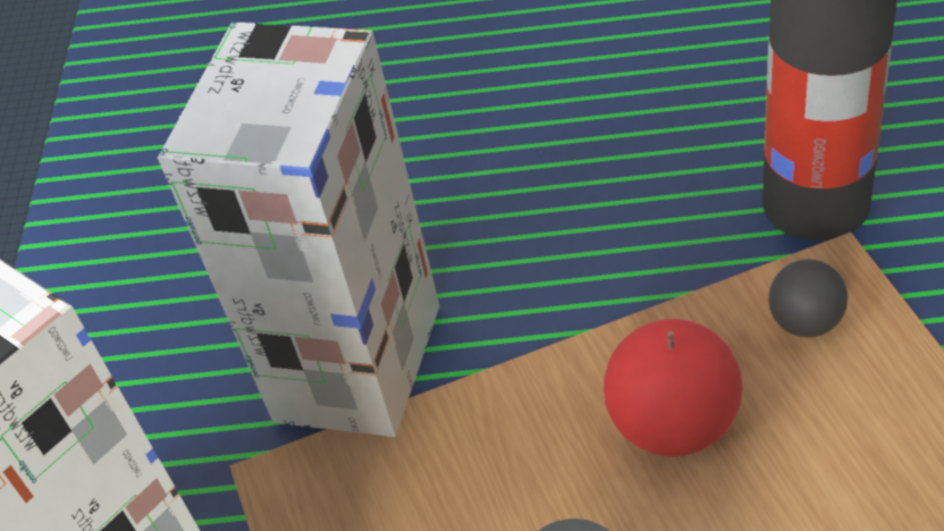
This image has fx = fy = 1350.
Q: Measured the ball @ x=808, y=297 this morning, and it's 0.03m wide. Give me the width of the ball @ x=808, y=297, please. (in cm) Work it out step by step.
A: Actual size ≈ 3.0 cm (given)
So the width is 3.0 cm.
